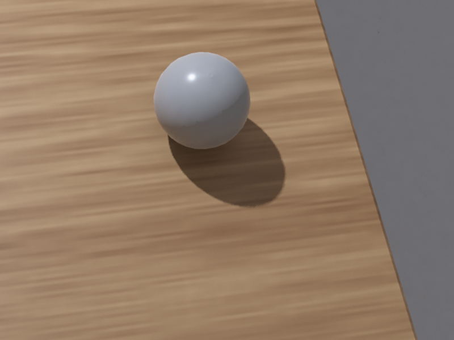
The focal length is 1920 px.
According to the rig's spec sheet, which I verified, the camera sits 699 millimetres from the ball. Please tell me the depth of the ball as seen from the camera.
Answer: According to the information above, 699 millimetres.
